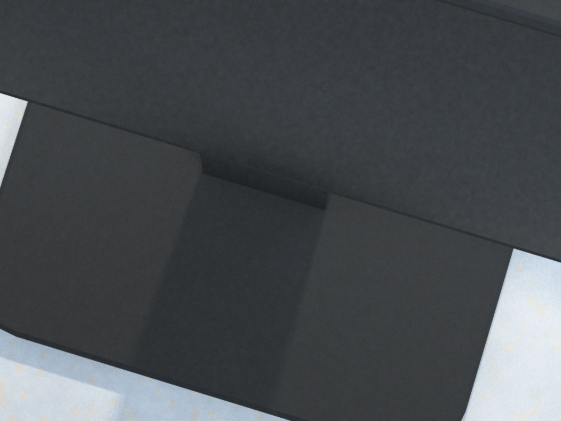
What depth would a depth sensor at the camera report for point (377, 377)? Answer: approximately 1033 millimetres
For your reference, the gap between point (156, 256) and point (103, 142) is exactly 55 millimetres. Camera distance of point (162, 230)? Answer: approximately 1043 millimetres
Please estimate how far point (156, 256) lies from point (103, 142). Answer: 55 millimetres
